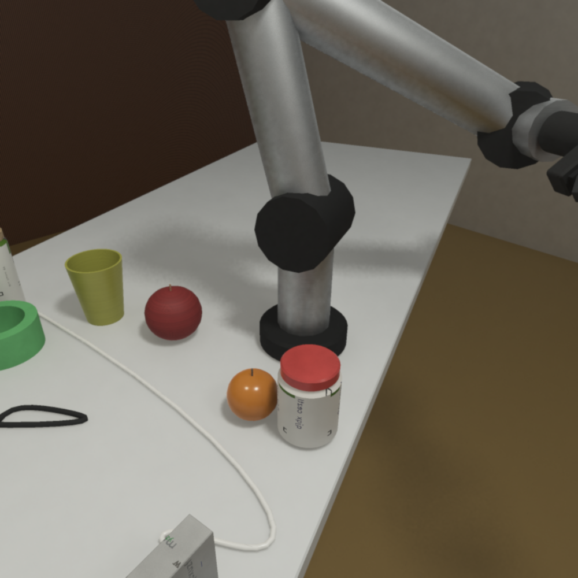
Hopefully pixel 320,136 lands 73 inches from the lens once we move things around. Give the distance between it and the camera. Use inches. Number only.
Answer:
158.1
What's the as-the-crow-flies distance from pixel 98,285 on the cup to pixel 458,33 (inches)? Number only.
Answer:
120.4
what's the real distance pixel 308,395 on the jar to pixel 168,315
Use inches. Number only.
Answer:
10.4
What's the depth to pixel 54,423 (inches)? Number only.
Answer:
22.1
